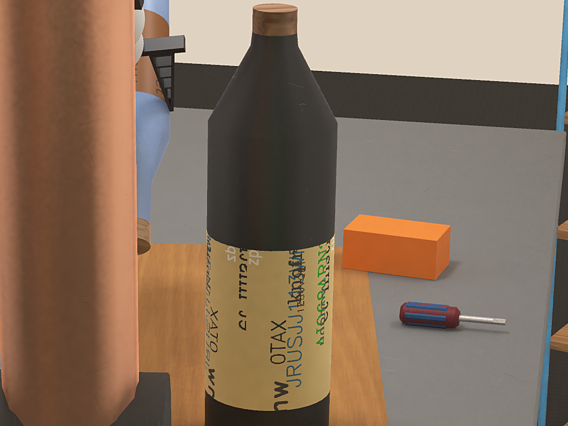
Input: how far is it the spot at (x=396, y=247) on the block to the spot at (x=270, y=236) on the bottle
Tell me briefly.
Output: 44.4cm
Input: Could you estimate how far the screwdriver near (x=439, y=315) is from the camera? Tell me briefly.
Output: 168.4cm or so.
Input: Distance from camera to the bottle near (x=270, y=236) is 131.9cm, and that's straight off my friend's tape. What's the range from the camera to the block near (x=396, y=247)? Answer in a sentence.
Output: It's 173.1cm away.
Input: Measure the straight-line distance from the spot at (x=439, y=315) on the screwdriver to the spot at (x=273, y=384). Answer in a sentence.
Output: I get 29.3cm.
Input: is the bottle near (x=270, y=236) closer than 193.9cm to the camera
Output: Yes.
